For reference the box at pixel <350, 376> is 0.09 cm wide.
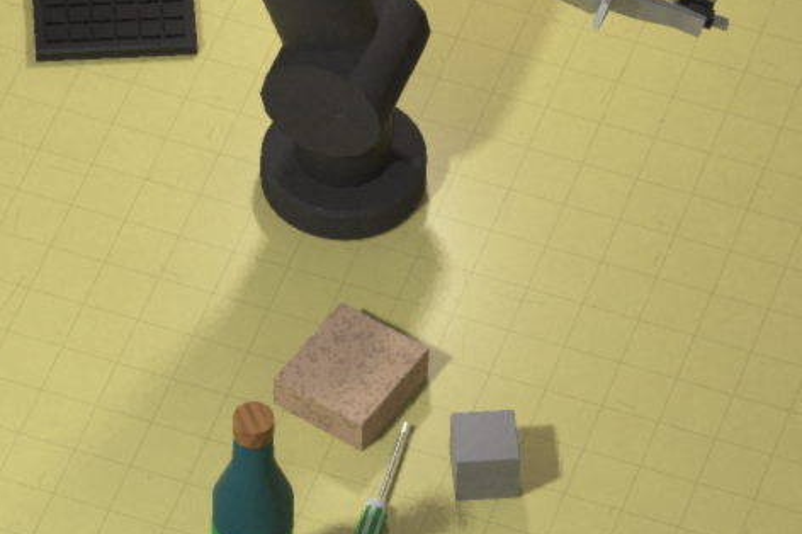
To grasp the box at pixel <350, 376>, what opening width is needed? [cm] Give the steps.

0.09 cm can't be right, so I'll go by the picture.
Distance from the camera ≈ 526.2 cm
Edges: (307, 338), (394, 413)
Apparent size = √((394 − 307)² + (413 − 338)²) = 115 px
Focal length ≈ 6880 px
Actual size = distance from the camera × apparent size ÷ focal length = 526.2 × 115 ÷ 6880 = 8.8 cm
